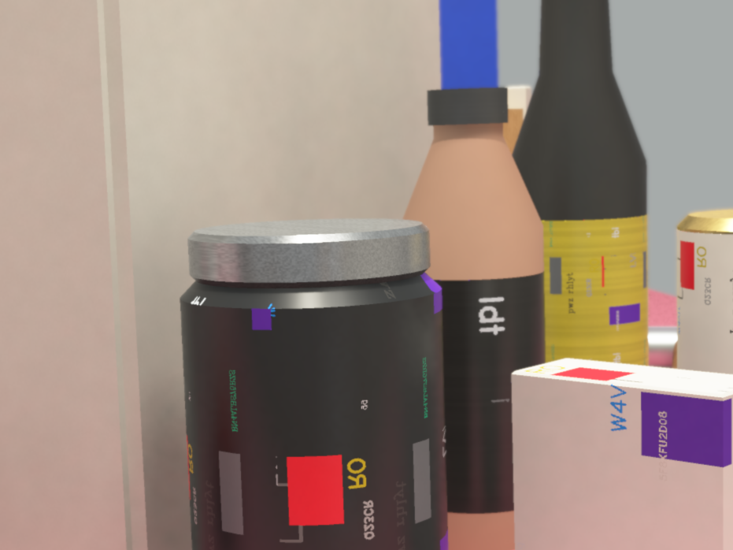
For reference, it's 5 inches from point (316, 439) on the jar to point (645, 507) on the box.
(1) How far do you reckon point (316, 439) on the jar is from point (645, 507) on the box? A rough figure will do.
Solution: 5 inches
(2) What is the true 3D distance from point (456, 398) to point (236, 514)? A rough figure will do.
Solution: 7 inches
